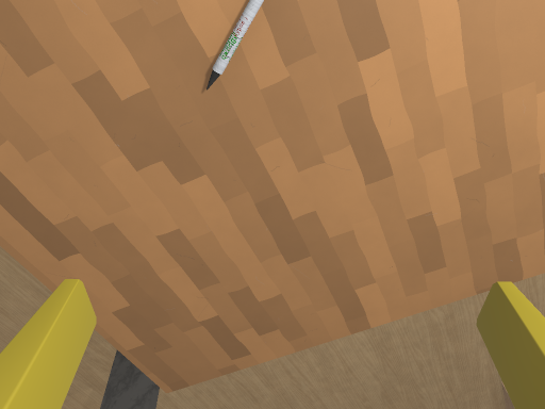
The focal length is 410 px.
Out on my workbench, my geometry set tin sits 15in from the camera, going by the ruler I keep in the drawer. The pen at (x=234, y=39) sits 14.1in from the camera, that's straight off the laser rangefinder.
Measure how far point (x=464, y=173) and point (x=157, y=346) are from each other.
~19.2in.

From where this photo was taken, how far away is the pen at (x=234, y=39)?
14.1in.

